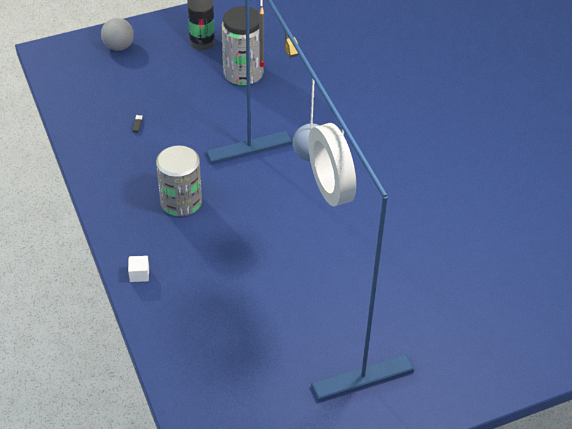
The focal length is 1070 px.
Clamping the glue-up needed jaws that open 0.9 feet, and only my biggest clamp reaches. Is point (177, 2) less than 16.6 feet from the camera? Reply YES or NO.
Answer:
YES
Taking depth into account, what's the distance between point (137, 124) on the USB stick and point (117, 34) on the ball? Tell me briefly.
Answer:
Straight line: 0.7 feet.
